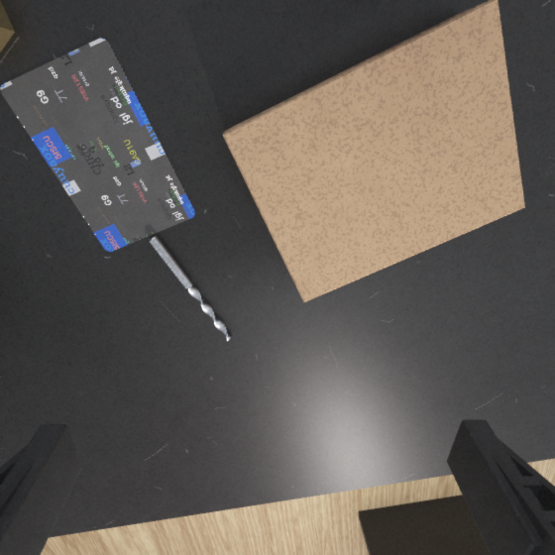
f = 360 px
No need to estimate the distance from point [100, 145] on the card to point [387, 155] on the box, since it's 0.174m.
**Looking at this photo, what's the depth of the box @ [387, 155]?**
About 0.206m

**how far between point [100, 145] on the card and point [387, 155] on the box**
0.174m

